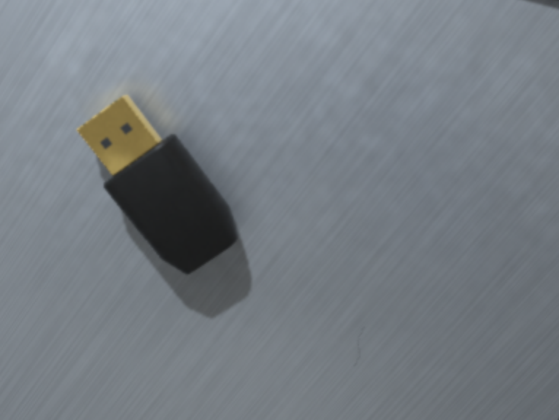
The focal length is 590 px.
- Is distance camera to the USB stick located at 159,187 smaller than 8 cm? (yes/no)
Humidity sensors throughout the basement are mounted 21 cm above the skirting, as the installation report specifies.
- no
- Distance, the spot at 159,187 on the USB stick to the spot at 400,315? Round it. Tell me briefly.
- About 6 cm apart.
